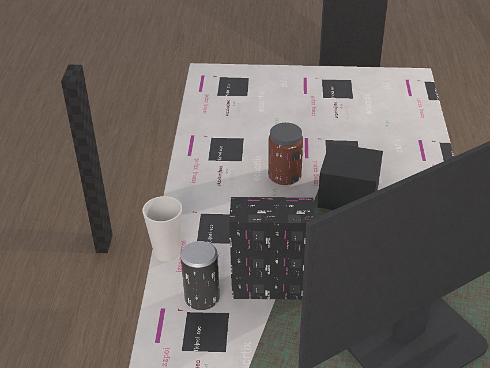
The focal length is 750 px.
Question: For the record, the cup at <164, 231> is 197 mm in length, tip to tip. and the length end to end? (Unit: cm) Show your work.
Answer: Actual span ≈ 19.7 cm, as given
Answer: 19.7 cm
